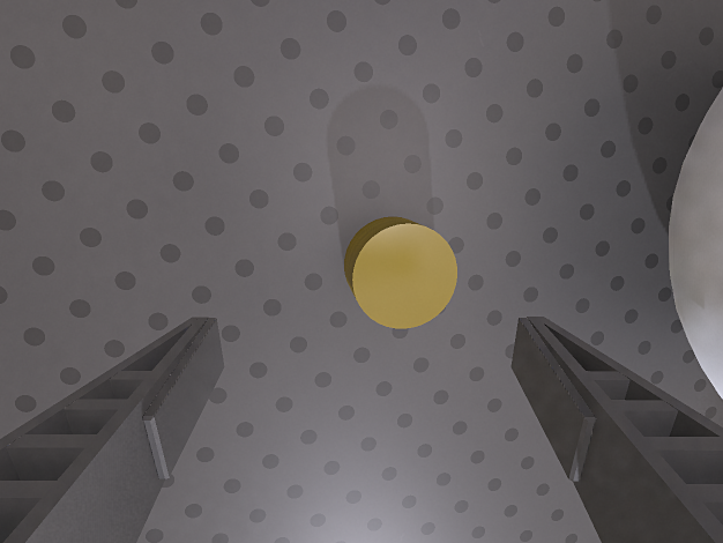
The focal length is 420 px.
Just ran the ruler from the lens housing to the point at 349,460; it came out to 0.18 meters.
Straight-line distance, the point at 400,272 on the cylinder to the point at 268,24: 0.09 meters.
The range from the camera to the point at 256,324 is 0.16 meters.
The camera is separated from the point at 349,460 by 0.18 meters.
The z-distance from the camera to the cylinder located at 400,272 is 0.14 meters.
